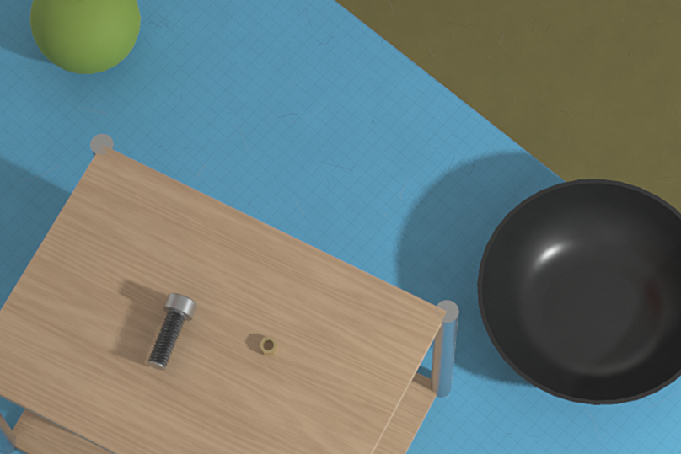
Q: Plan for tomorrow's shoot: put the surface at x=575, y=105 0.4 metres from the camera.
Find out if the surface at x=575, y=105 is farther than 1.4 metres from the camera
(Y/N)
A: Y
